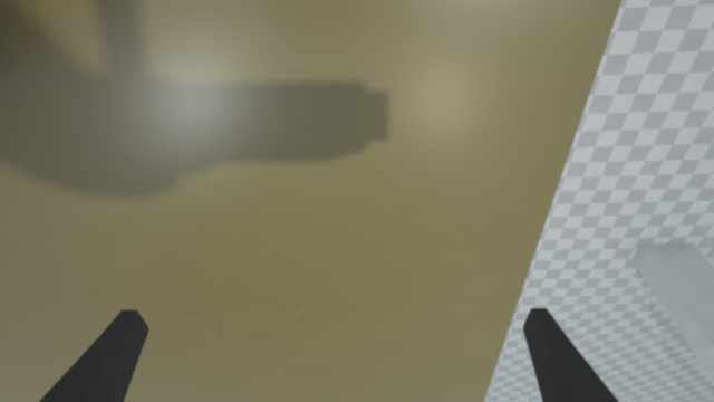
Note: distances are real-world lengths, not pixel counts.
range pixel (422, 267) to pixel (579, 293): 177 centimetres
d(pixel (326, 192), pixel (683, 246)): 181 centimetres
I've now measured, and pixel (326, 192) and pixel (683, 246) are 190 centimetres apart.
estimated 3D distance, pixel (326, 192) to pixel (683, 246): 190 centimetres
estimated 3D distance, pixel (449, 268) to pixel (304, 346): 17 centimetres
